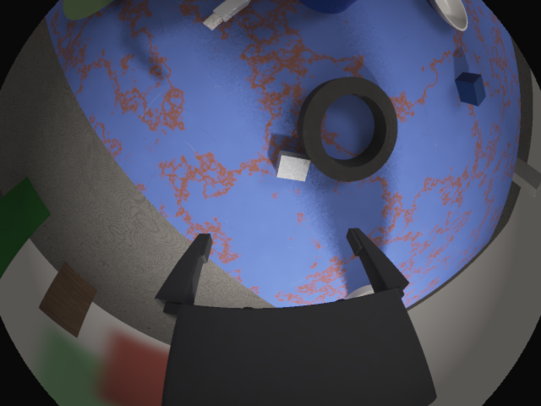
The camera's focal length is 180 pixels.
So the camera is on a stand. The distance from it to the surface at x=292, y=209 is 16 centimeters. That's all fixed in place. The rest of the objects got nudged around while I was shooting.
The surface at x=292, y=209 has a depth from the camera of 16 centimeters.
